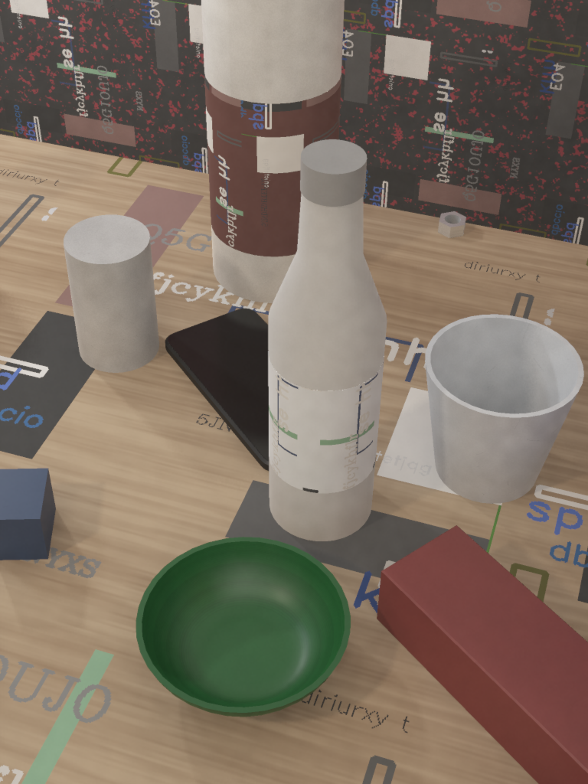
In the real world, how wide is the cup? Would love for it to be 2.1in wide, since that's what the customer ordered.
~3.2in
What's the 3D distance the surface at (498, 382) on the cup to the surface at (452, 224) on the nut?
~8.3in
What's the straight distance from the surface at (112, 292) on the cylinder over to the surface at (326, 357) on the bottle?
~8in
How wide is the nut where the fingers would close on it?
~0.7in
